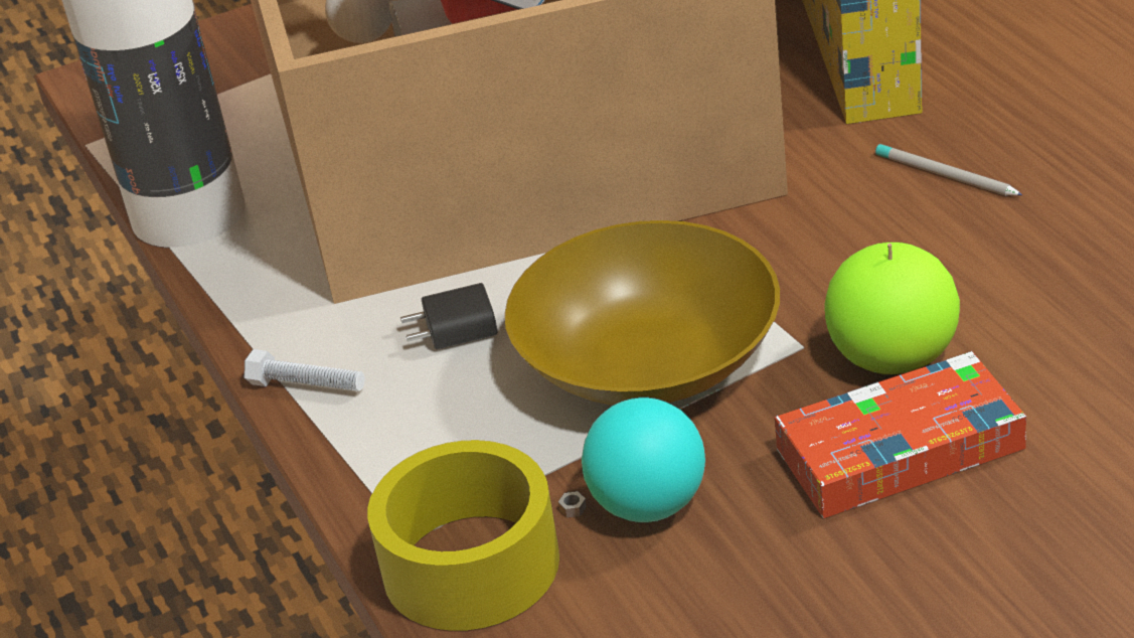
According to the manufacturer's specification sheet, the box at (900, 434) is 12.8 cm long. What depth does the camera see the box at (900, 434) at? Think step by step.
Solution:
Physical size ~ 12.8 cm (from the question)
Opposite edges: (791, 470), (1009, 397)
Apparent size = sqrt((1009 - 791)**2 + (470 - 397)**2) = 230 px
Focal length ~ 2130 px
Depth = focal length * physical size / apparent size = 2130 * 12.8 / 230 = 118.5 cm
